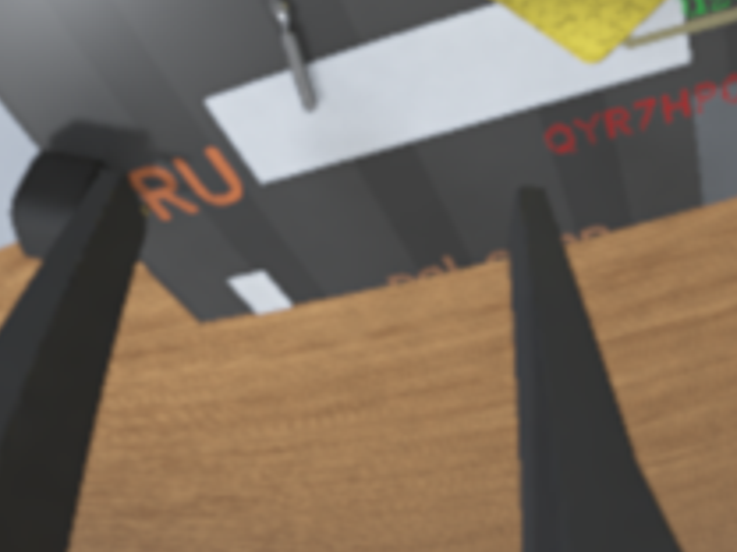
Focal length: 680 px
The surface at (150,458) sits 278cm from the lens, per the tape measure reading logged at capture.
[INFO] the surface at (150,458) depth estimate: 278cm
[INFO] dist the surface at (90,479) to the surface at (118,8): 341cm
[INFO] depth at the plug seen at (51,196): 24cm
